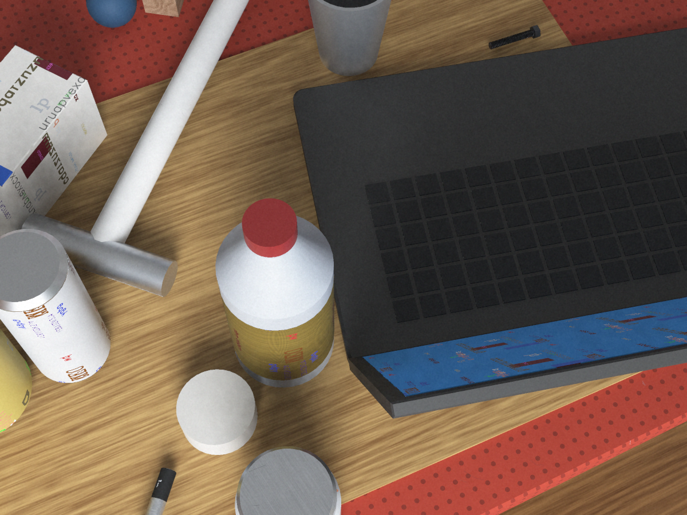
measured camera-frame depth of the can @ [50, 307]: 60 centimetres.
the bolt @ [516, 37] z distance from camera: 83 centimetres.
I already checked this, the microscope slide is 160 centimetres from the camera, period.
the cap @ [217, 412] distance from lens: 67 centimetres.
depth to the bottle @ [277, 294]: 58 centimetres.
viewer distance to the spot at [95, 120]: 76 centimetres.
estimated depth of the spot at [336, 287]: 72 centimetres.
